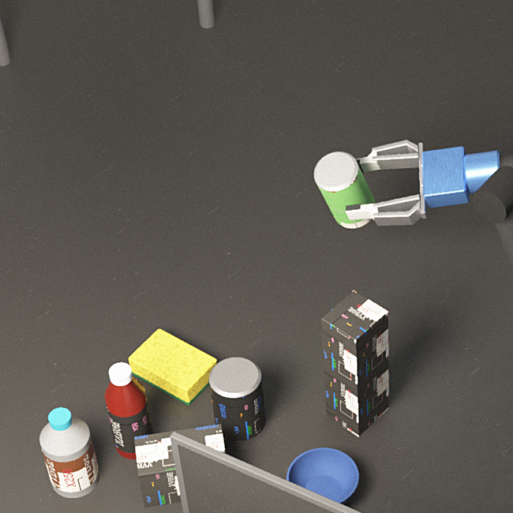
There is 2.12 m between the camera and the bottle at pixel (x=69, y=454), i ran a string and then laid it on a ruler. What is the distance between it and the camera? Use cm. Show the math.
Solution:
Distance ≈ 212.0 cm, as given
No estimate is needed, so the answer is 212.0 cm.
